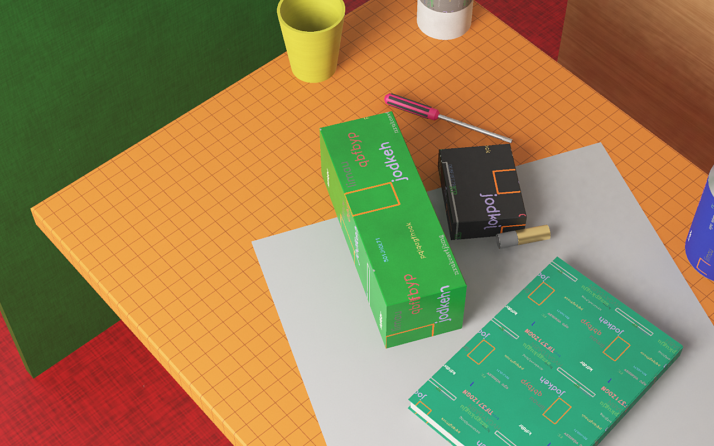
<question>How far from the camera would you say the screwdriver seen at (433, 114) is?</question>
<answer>About 127 centimetres.</answer>
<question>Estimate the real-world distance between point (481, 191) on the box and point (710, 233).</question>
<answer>About 21.5 centimetres.</answer>
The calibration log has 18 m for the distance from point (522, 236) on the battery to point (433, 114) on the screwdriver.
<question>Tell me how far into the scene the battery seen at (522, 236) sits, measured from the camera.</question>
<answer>About 117.4 centimetres.</answer>
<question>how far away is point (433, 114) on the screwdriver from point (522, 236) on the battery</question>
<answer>About 17.6 centimetres, going by the photo. Is 18 m a typo?</answer>
